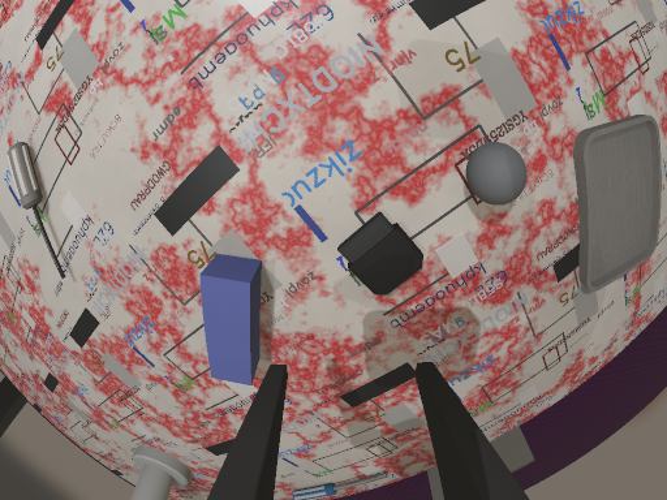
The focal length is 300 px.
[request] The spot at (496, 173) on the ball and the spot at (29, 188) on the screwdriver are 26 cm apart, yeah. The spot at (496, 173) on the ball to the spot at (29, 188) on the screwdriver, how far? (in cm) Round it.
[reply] 26 cm
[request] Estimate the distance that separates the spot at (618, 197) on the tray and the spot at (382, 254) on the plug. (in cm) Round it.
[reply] Approx. 16 cm
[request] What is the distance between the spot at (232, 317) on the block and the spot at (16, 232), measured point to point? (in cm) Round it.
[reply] Approx. 21 cm
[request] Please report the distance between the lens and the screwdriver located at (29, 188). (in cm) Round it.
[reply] Approx. 12 cm
